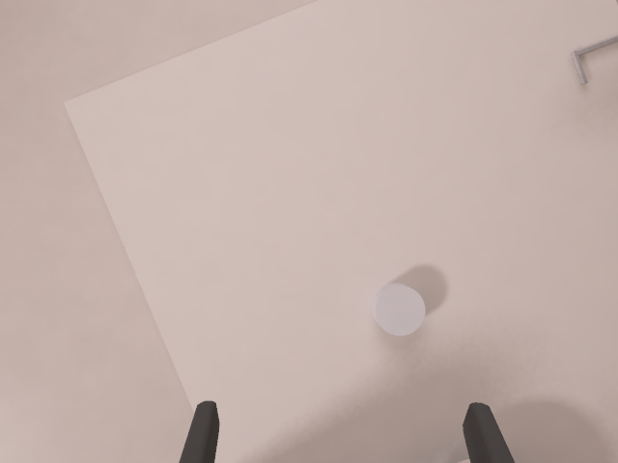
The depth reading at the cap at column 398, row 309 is 25.4 cm.
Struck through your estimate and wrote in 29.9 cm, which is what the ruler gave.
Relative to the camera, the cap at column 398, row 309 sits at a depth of 29.9 cm.
